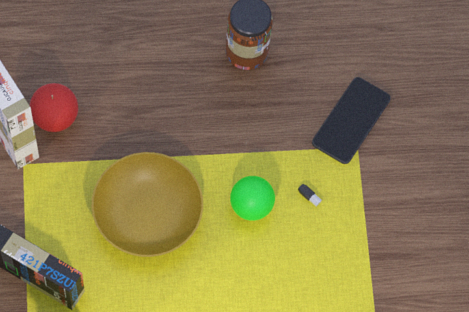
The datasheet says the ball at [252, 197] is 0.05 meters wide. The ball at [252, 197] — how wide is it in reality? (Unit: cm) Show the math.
True span = 5.0 cm (your figure)
No estimate is needed, so the answer is 5.0 cm.
